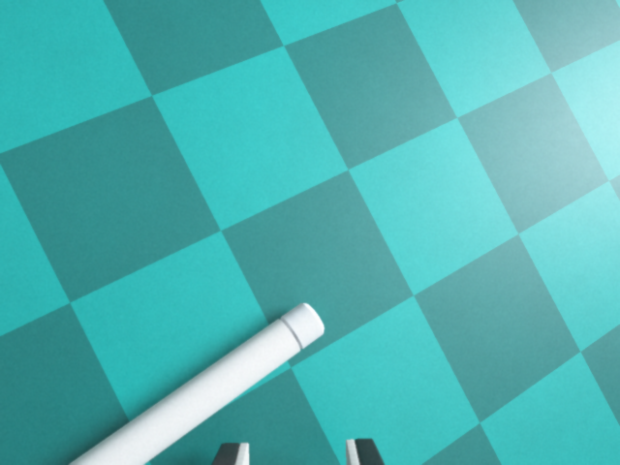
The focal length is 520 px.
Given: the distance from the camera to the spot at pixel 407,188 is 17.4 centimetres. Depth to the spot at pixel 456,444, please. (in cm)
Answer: Roughly 16.4 cm.
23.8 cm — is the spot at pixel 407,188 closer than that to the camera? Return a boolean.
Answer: True
